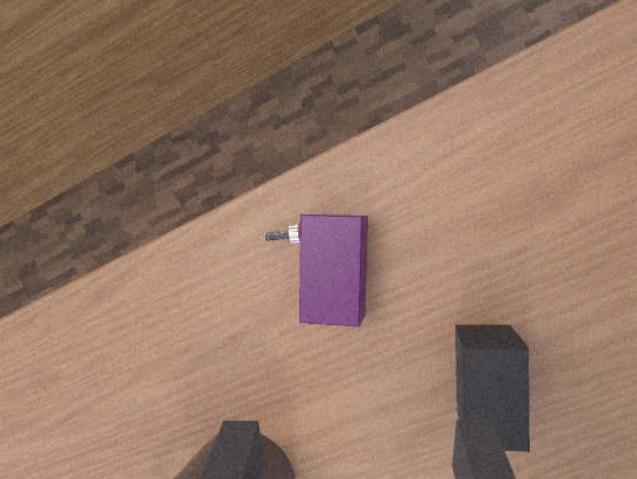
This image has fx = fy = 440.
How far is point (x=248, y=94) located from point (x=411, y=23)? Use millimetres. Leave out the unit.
358
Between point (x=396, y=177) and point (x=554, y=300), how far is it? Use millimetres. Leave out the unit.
122
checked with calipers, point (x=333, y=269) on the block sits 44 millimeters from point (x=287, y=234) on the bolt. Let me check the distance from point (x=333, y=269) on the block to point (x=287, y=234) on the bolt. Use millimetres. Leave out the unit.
44
